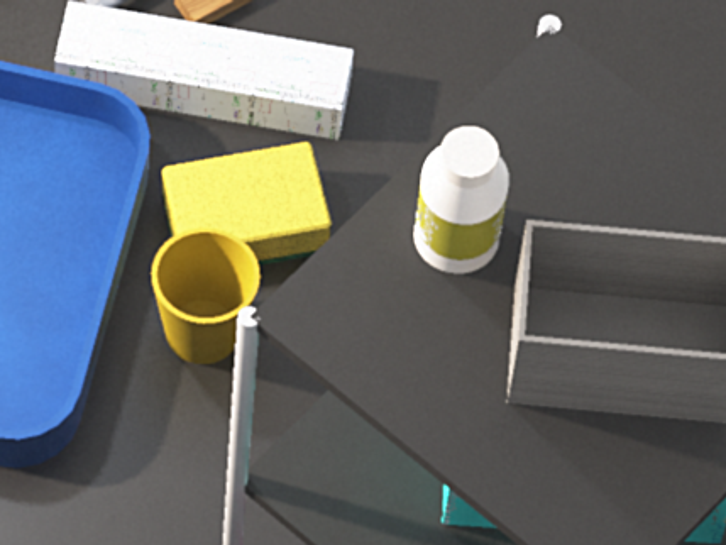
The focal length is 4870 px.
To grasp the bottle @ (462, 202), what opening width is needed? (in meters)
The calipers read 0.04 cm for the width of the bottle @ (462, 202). It looks closer to 0.04 m, so I'd double-check that 0.04 cm.
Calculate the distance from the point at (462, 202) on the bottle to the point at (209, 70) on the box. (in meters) 0.58 m.
